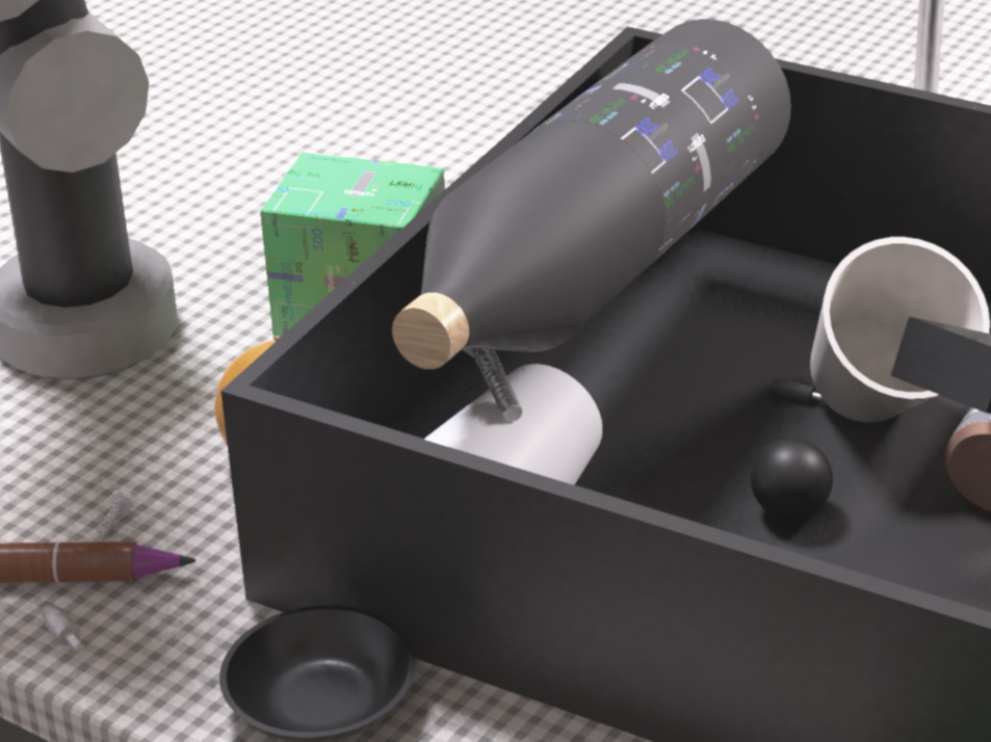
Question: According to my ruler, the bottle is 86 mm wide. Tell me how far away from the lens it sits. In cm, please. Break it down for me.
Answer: True span = 8.6 cm (given)
Endpoints: (525, 136), (645, 268)
Span in pixels = sqrt((645 - 525)**2 + (268 - 136)**2) = 178 px
Focal length ~ 2410 px
Depth = focal length * true span / span in pixels = 2410 * 8.6 / 178 = 116.4 cm
